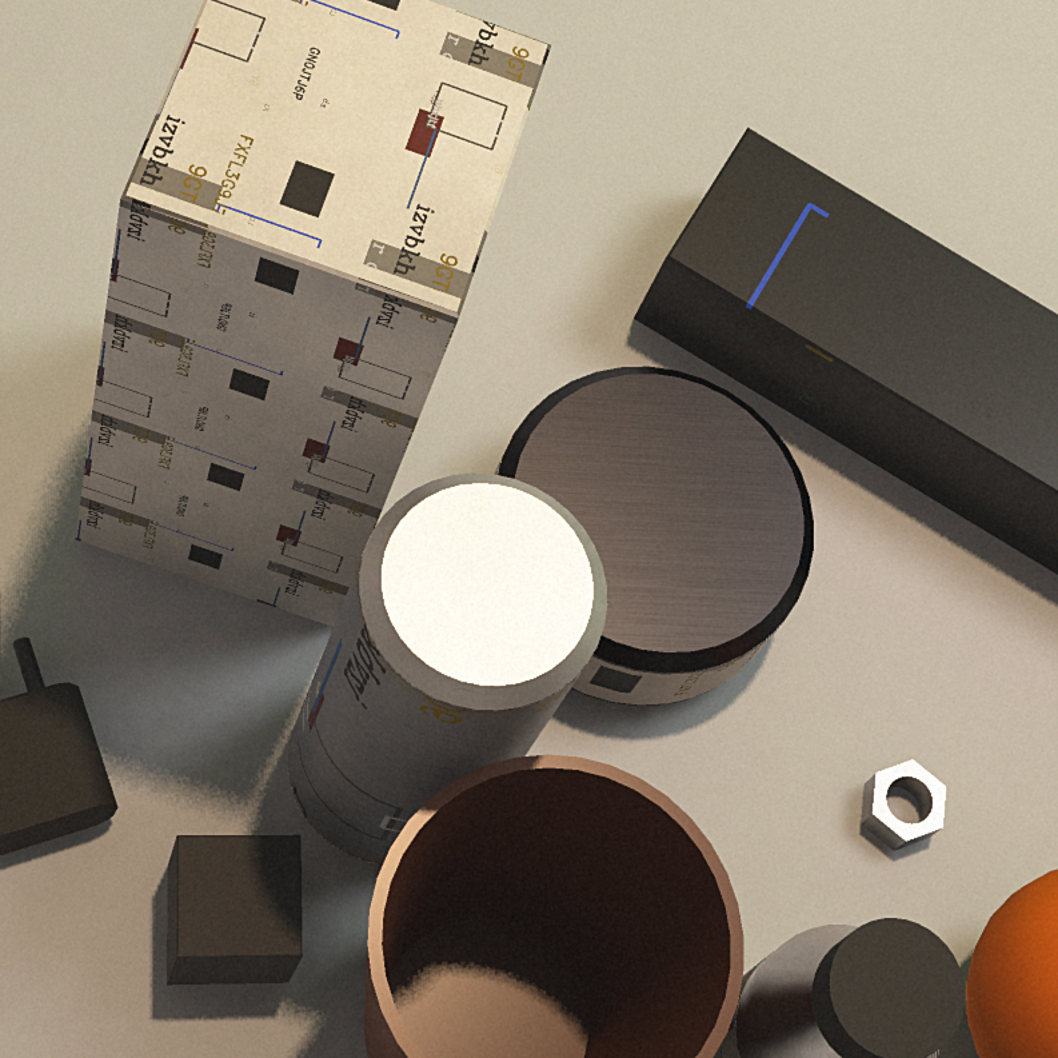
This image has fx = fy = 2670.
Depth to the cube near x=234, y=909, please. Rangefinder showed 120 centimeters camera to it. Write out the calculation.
Depth ≈ 120.0 cm, as given
Answer: 120.0 cm
